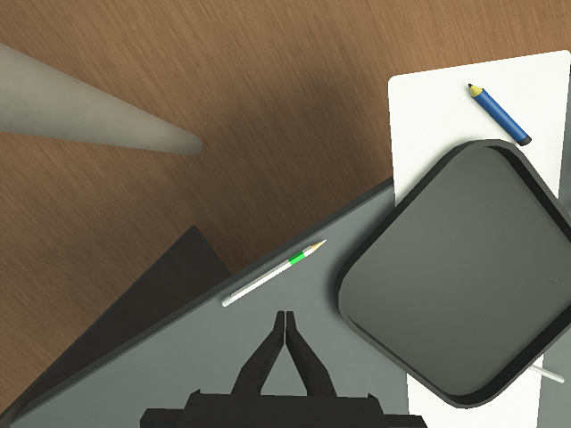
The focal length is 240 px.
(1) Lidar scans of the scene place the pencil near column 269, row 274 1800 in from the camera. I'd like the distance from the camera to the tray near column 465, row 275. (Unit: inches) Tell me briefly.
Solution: 11.6 in, roughly.
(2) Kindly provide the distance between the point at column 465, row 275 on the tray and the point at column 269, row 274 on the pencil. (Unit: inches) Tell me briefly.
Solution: They're about 9.6 in apart.
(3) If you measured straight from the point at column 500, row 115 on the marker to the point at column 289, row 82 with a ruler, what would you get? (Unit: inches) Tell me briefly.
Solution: roughly 36.8 in
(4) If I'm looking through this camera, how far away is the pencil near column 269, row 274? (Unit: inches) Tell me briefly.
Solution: Roughly 10.2 in. The 1800 in figure must have the wrong number or unit.
